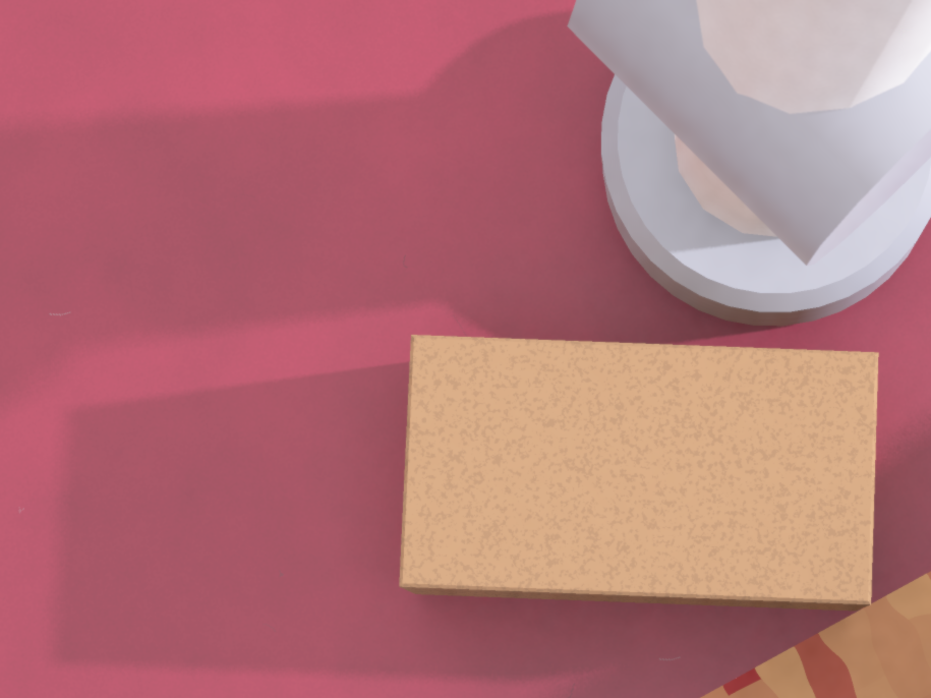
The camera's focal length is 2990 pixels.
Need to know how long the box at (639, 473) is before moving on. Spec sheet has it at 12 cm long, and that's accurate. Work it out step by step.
Real size ~ 12.0 cm, as given
So the length is 12.0 cm.
